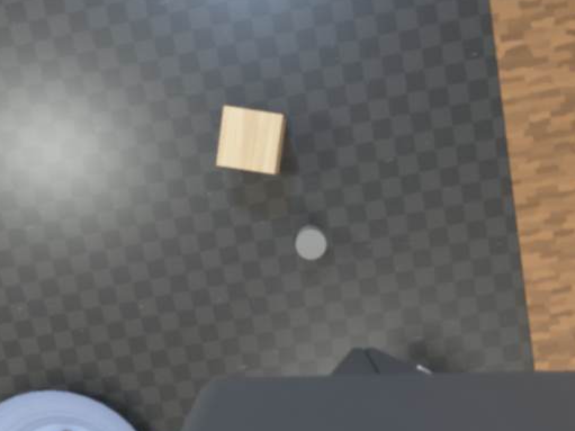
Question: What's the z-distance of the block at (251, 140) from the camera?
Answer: 346 millimeters

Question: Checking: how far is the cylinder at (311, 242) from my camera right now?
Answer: 370 millimeters

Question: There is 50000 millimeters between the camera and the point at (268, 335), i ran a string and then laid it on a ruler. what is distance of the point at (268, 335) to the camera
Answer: That 50000 millimeters doesn't fit this picture. I'd estimate 410 millimeters.

